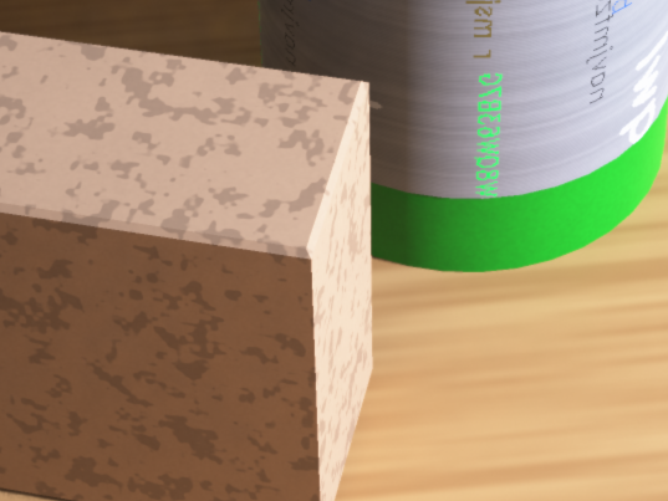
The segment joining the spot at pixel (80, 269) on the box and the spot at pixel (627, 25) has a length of 86 mm.
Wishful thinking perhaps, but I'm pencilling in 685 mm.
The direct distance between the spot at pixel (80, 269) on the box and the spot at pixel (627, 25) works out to 86 mm.
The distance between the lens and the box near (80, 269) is 293 mm.
